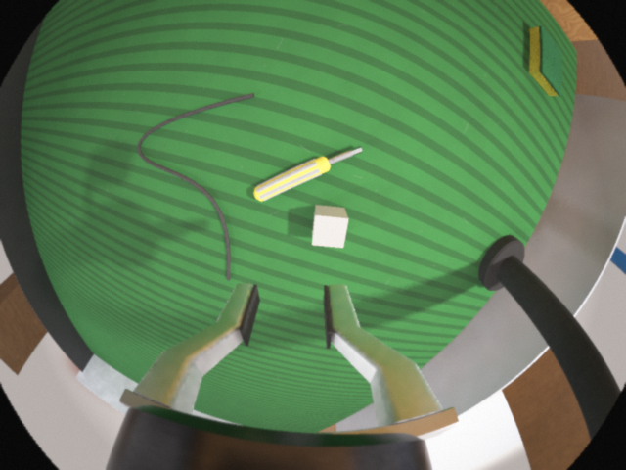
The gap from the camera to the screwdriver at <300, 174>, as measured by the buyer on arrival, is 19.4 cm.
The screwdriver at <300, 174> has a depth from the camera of 19.4 cm.
